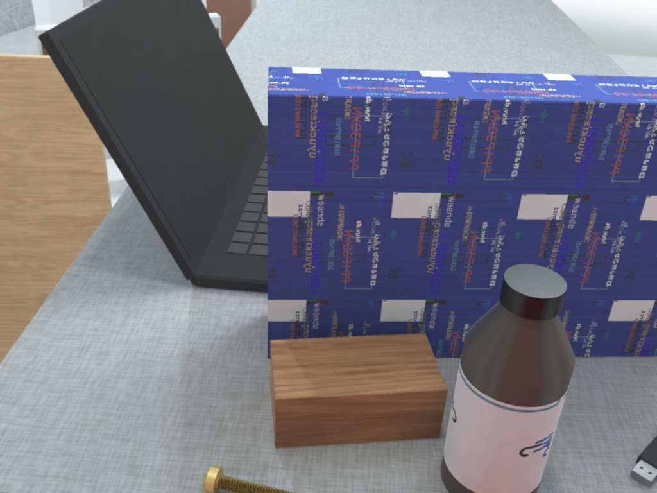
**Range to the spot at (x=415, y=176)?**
~16.7 in

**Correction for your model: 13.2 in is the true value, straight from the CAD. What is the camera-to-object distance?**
13.2 in

